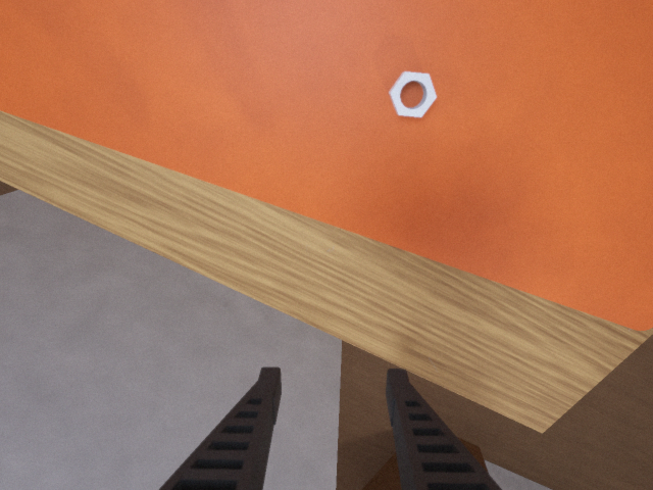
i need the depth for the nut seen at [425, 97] 177mm
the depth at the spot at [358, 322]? 241mm
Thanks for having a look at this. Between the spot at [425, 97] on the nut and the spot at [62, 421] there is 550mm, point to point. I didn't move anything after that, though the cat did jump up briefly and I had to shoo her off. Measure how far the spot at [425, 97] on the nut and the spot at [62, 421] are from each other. 550mm
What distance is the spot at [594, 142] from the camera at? 187mm
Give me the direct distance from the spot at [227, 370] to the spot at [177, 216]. 494mm
